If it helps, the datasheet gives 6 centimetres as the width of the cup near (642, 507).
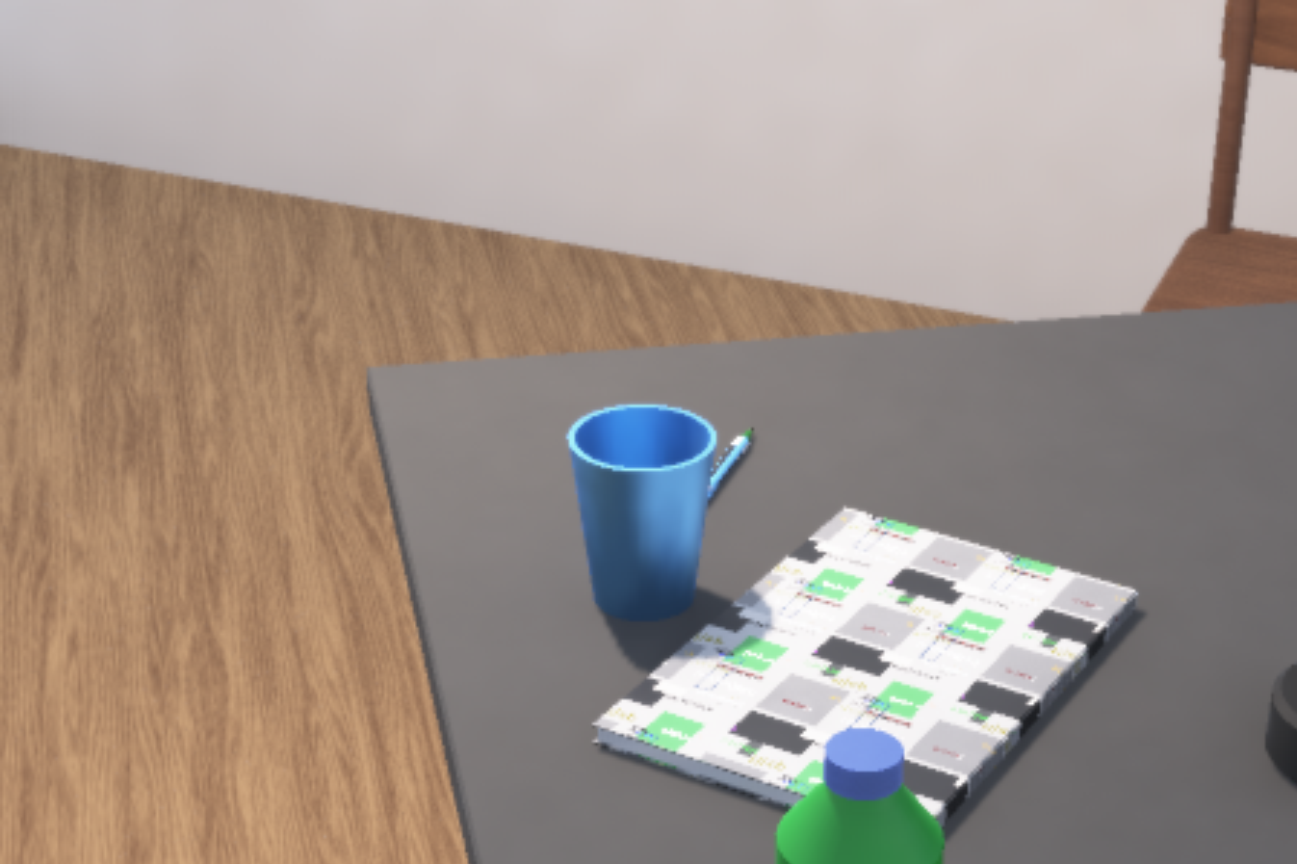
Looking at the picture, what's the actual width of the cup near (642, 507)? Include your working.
Physical size = 6.0 cm, as given
Answer: 6.0 cm
